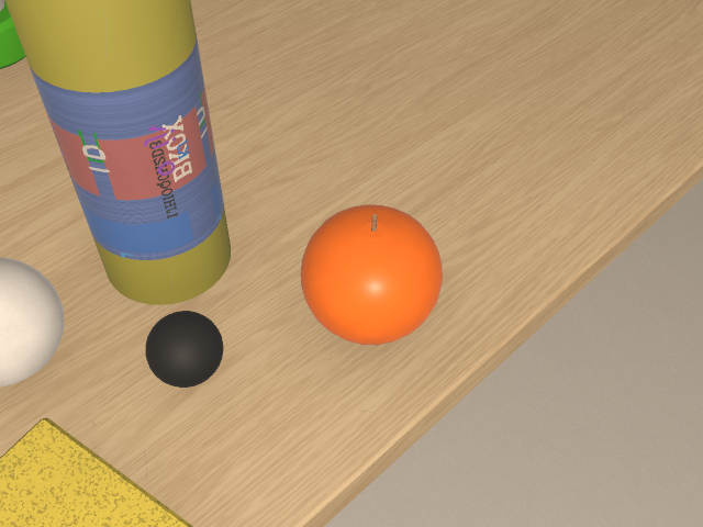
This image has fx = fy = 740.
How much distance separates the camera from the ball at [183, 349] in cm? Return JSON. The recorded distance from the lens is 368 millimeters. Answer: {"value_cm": 36.8}
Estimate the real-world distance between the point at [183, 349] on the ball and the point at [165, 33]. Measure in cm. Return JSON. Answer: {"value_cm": 15.1}
